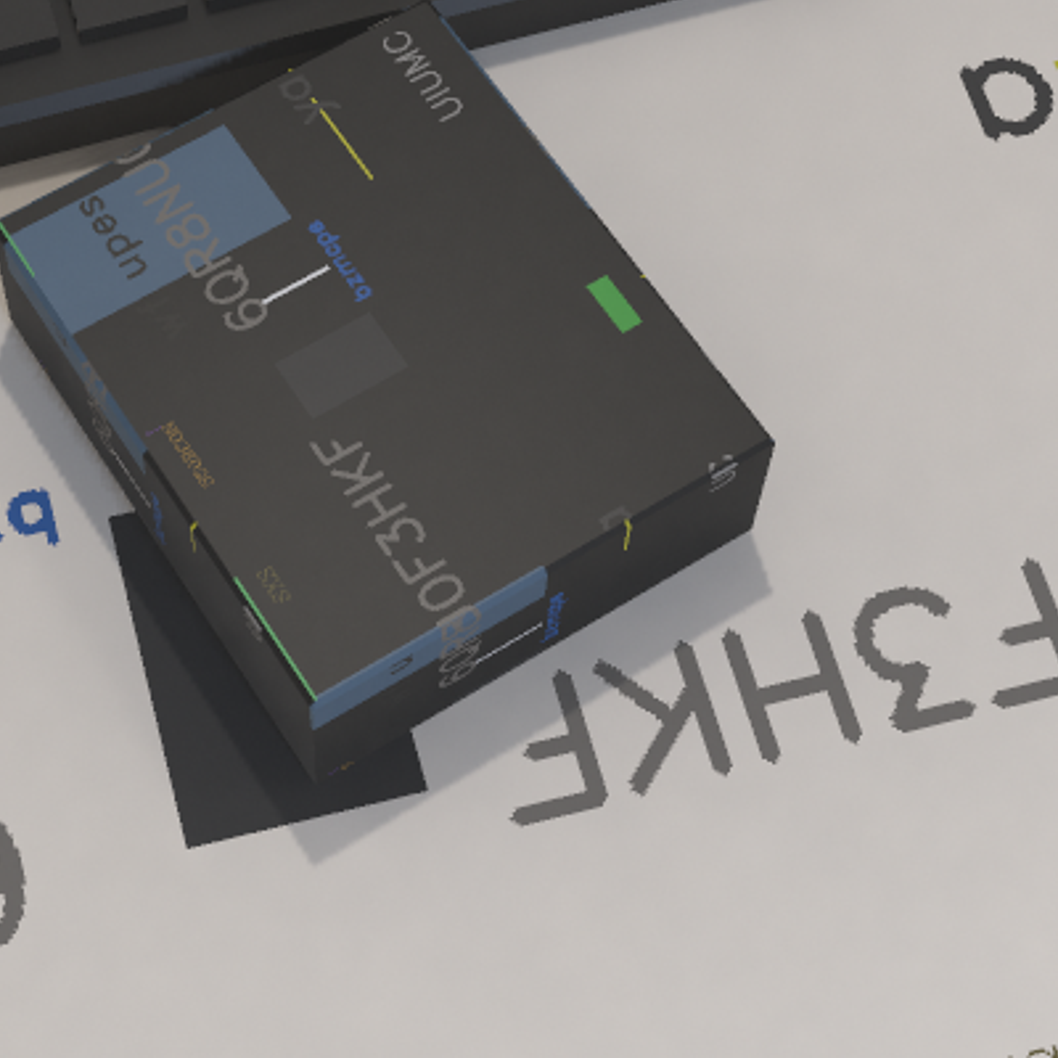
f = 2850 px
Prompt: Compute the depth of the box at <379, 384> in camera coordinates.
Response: 37 centimetres.

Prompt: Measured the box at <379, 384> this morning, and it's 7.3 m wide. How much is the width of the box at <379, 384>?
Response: 7.3 m can't be right. It looks like about 7.3 centimetres.

